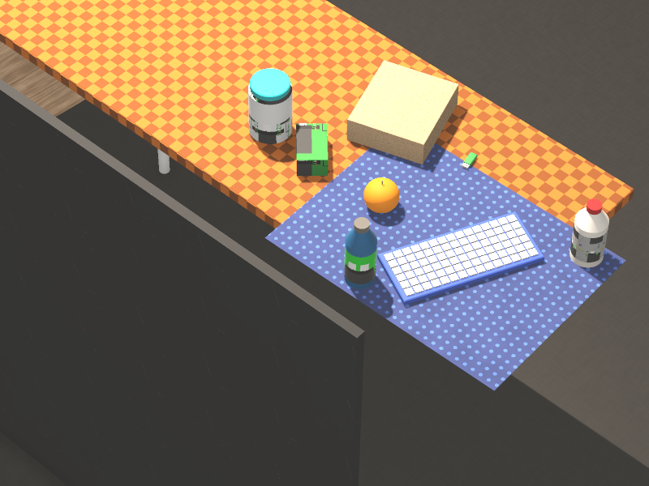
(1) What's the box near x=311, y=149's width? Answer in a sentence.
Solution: The box near x=311, y=149 has a width of 6 centimetres.
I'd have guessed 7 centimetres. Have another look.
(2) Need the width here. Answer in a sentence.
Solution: The physical width of the box near x=311, y=149 comes out to 6 centimetres.
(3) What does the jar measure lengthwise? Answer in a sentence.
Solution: The true length of the jar, not its pixel size, is 16 centimetres.
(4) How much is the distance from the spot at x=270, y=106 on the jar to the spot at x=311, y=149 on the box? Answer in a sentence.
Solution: The vector from the spot at x=270, y=106 on the jar to the spot at x=311, y=149 on the box has a length of 12 centimetres.
